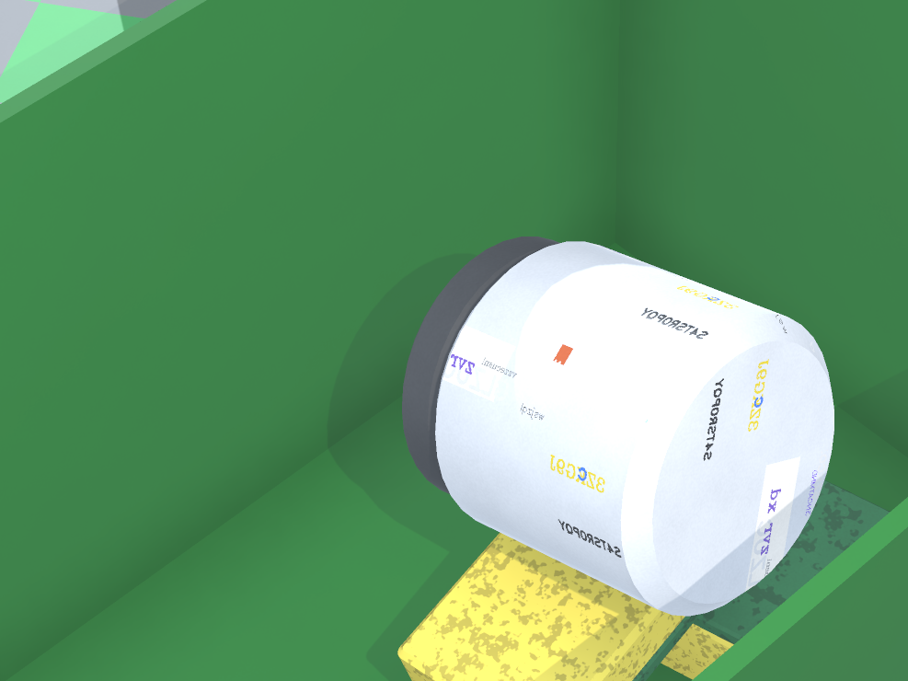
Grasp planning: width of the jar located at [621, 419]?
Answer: 3.4 in.
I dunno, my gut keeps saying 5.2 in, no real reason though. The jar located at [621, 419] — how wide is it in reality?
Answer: 3.4 in.
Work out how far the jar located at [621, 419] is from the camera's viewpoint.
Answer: 27.7 in.
